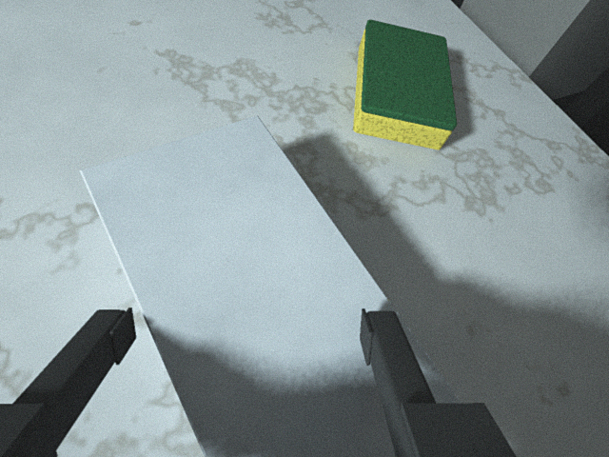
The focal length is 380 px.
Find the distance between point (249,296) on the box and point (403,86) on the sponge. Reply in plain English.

roughly 18.9 cm

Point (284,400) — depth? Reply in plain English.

Approximately 13.8 cm.

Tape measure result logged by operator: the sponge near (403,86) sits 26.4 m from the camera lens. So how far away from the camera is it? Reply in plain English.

About 26.4 cm, going by the photo. Is 26.4 m a typo?

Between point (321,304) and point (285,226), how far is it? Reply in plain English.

Roughly 3.9 cm in a straight line.

